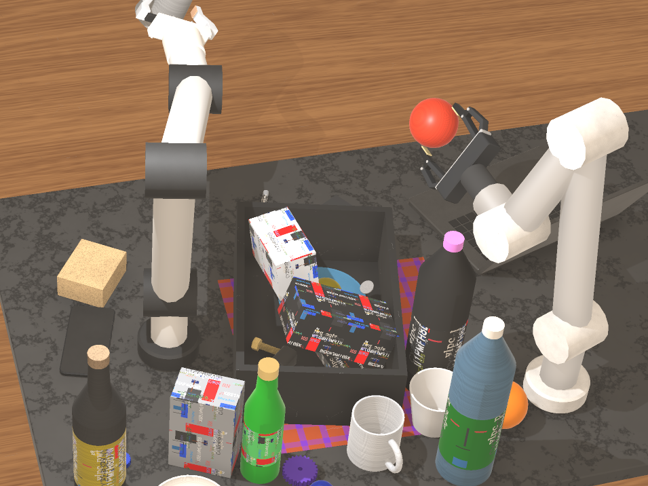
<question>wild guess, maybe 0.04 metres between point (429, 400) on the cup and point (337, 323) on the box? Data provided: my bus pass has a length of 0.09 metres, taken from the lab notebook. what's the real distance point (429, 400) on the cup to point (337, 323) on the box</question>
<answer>0.21 metres</answer>
